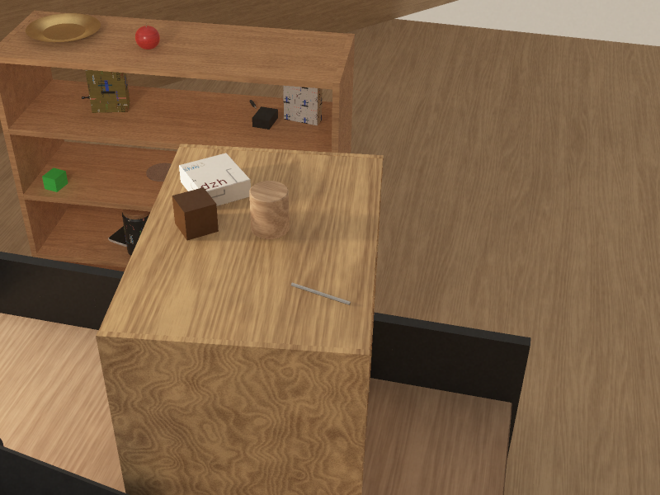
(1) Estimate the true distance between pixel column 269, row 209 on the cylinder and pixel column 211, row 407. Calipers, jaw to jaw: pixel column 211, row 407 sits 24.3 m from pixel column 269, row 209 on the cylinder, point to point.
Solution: About 24.3 centimetres, going by the photo. Is 24.3 m a typo?
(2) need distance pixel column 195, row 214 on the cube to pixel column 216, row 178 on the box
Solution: Approx. 9.5 centimetres
